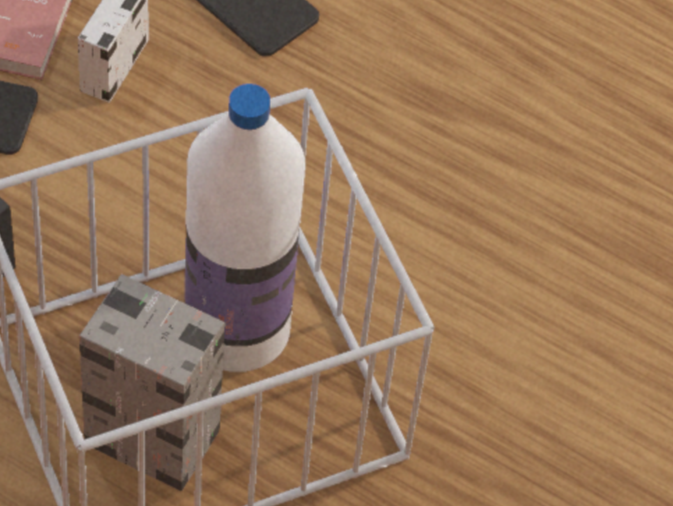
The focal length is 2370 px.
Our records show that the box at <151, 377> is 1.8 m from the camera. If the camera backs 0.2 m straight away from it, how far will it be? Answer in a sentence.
That comes to 2 m.
